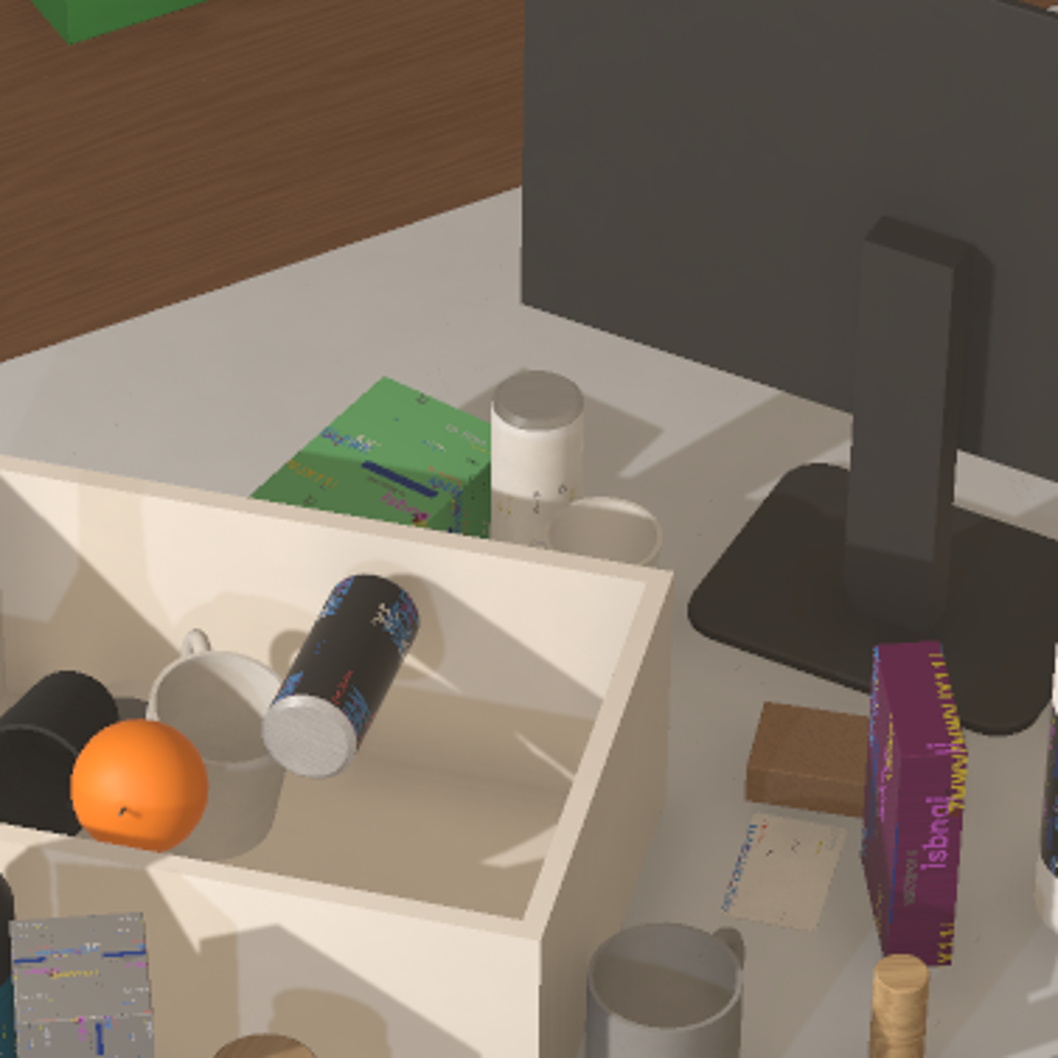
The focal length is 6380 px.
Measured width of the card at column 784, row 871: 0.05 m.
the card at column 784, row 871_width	0.05 m
